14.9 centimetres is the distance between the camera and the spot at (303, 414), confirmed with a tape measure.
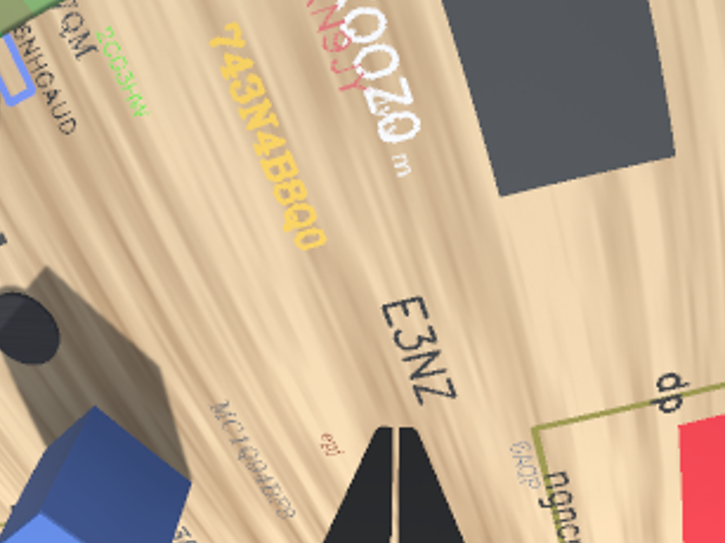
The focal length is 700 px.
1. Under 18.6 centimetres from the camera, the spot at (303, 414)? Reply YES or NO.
YES.
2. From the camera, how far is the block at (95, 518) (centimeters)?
About 13.4 centimetres.
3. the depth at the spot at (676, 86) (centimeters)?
About 10.7 centimetres.
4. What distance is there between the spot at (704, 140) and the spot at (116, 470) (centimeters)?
About 13.7 centimetres.
